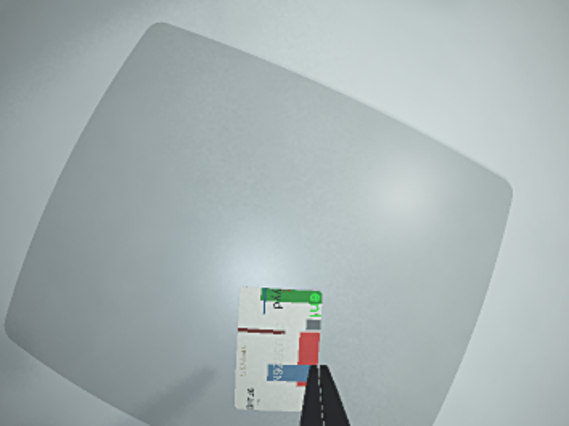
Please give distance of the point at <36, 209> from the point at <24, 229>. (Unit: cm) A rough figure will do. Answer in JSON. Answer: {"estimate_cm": 2}
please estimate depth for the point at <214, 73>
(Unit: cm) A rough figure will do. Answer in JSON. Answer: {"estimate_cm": 25}
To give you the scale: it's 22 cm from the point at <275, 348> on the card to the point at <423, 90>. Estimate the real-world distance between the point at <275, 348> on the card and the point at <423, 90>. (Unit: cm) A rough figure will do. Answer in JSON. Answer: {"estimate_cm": 22}
